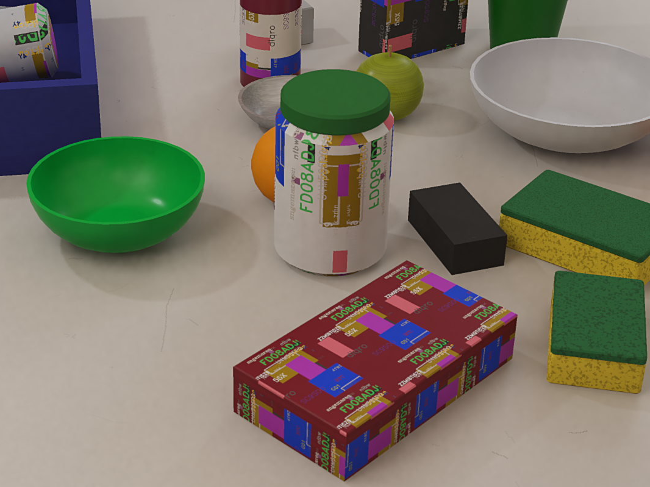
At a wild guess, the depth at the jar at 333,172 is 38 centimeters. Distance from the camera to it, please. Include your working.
Real size: about 14.3 cm
Endpoints: (328, 275), (336, 69)
Size in the image = sqrt((336 - 328)^2 + (275 - 69)^2) = 206 px
Focal length: about 1400 px
Depth = focal length * real size / size in the image = 1400 * 14.3 / 206 = 97.2 cm
